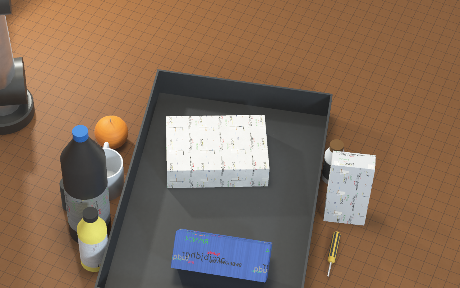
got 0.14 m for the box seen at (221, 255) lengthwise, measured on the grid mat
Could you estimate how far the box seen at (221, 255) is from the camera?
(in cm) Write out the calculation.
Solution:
Real size = 14.0 cm (given)
Edge pixels: (173, 248), (269, 262)
Size in the image = sqrt((269 - 173)**2 + (262 - 248)**2) = 97 px
Focal length ~ 1170 px
Distance = focal length * real size / size in the image = 1170 * 14.0 / 97 = 168.9 cm
